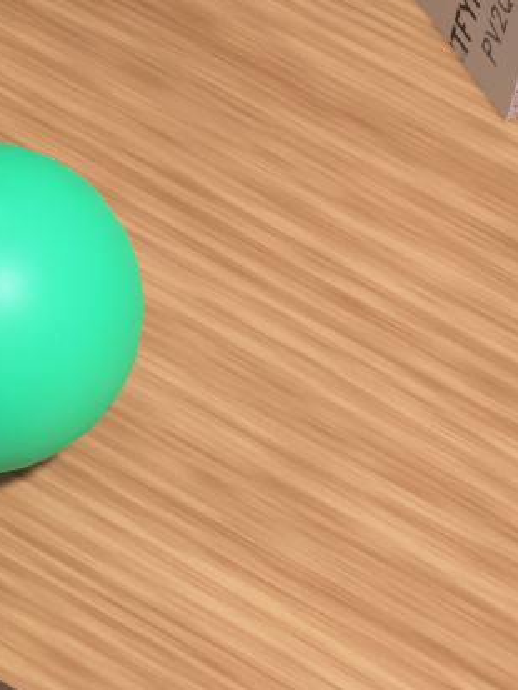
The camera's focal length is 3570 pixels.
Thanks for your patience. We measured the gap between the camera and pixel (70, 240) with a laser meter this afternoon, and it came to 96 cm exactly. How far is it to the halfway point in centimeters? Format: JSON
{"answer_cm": 48}

